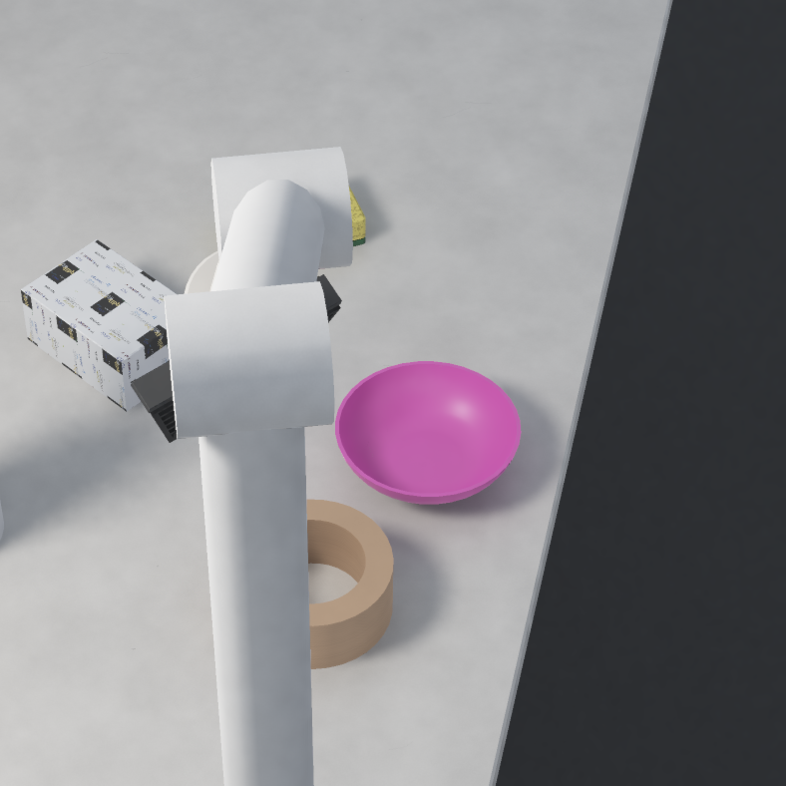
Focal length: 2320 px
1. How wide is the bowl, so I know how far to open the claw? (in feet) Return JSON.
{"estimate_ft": 0.4}
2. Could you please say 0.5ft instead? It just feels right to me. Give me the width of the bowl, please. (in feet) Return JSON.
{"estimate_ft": 0.4}
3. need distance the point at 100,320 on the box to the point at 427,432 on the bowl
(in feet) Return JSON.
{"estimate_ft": 0.9}
